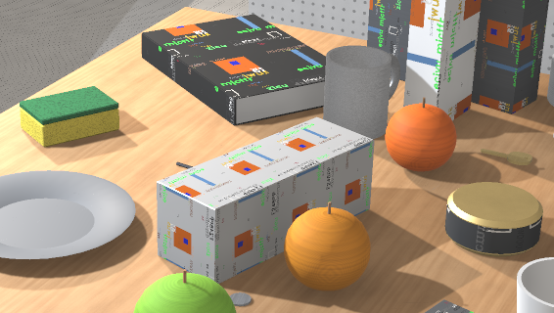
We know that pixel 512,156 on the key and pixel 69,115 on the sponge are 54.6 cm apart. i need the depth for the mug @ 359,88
around 160.2 cm
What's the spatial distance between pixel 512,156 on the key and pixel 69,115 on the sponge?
54.6 cm
